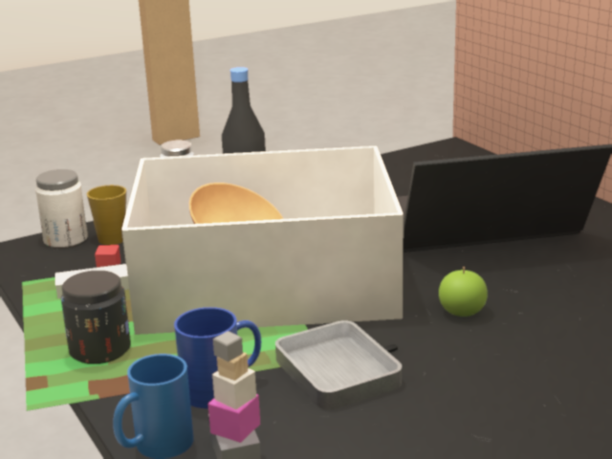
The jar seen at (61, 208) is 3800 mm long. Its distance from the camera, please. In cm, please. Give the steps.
3800 mm can't be right, so I'll go by the picture.
Actual span ~ 13.9 cm
Edge pixels: (55, 169), (66, 247)
Apparent span = sqrt((66 - 55)**2 + (247 - 169)**2) = 79 px
Focal length ~ 1000 px
Distance from the camera = focal length * actual span / apparent span = 1000 * 13.9 / 79 = 175.9 cm
